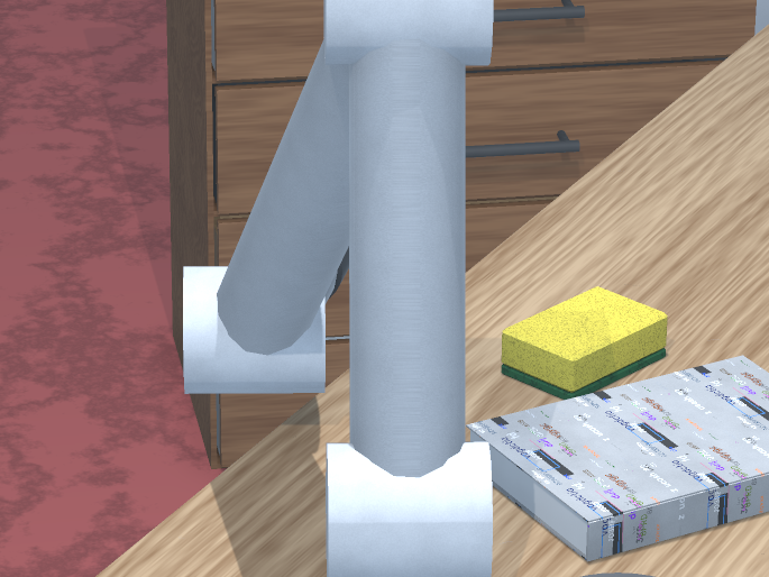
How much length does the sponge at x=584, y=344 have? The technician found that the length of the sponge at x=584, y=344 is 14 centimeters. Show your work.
True size = 14.0 cm, as given
No estimate is needed, so the answer is 14.0 cm.
